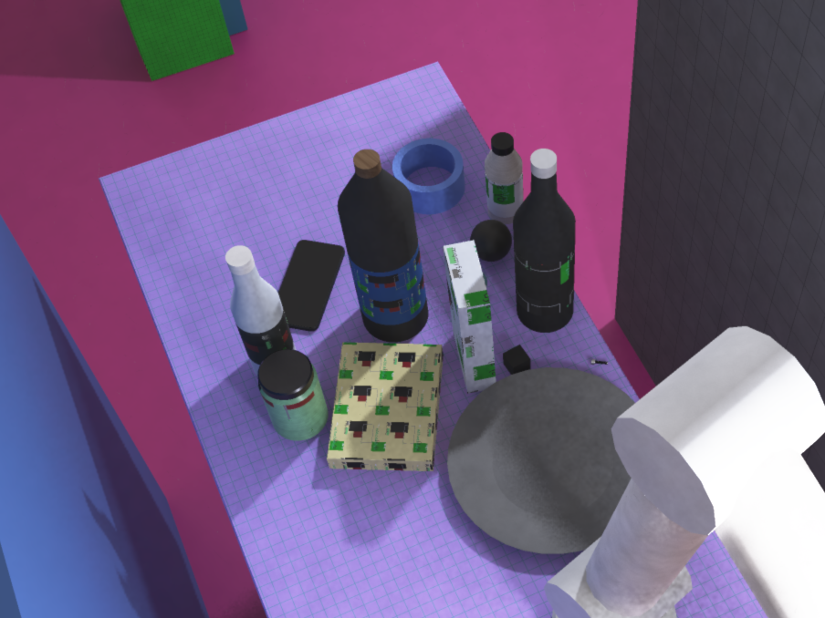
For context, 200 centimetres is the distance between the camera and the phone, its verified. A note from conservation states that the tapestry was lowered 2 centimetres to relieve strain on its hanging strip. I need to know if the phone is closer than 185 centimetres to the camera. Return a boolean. false
